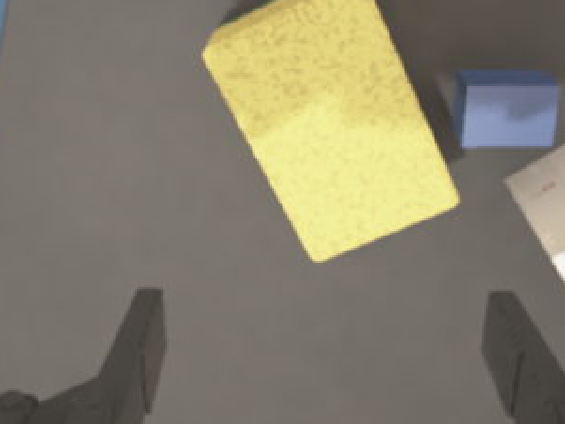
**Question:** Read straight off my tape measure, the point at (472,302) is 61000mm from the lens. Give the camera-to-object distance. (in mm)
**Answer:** Roughly 338mm. The 61000mm figure must have the wrong number or unit.

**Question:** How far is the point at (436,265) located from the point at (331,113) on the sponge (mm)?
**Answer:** 105mm

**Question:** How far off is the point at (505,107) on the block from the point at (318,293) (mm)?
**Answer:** 121mm

